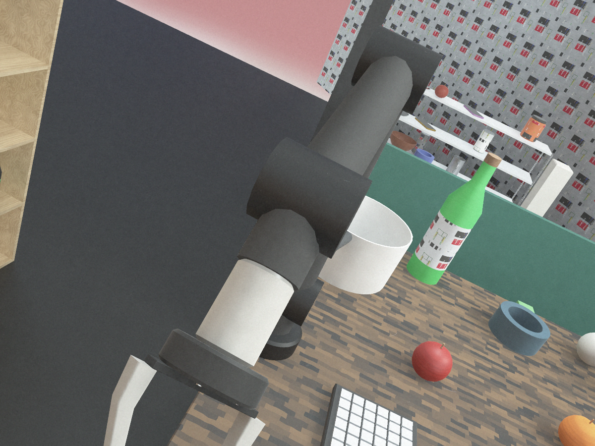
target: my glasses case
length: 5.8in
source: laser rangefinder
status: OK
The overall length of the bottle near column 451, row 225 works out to 12.1in.
